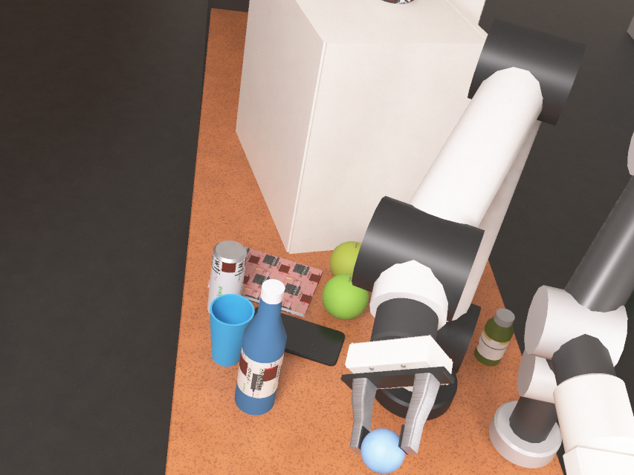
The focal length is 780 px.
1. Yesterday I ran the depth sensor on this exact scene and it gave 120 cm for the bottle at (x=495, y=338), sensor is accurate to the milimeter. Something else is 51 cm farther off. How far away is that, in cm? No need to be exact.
171 cm
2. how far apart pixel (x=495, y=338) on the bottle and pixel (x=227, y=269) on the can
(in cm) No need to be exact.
42 cm
